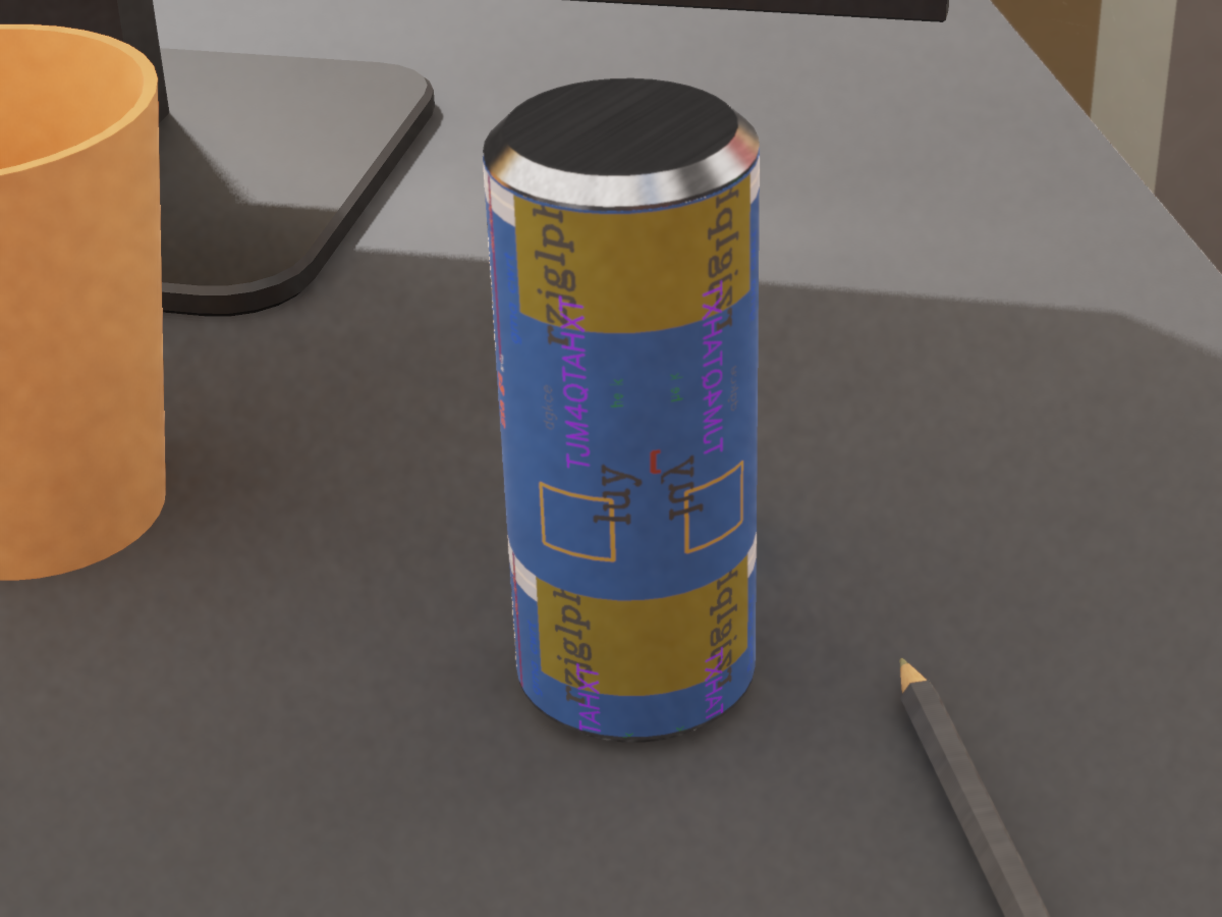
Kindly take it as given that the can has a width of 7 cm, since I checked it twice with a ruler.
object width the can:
7 cm
